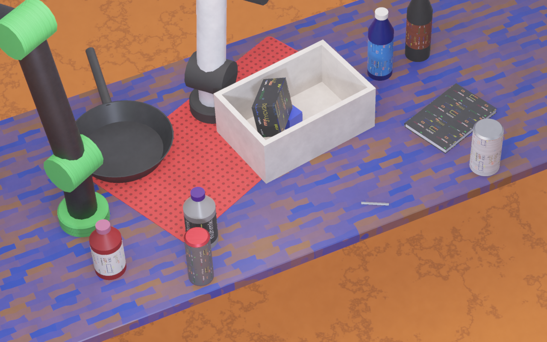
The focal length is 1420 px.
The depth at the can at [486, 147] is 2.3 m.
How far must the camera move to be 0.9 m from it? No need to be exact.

1.4 m.

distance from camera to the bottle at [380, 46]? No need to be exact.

About 2.5 m.

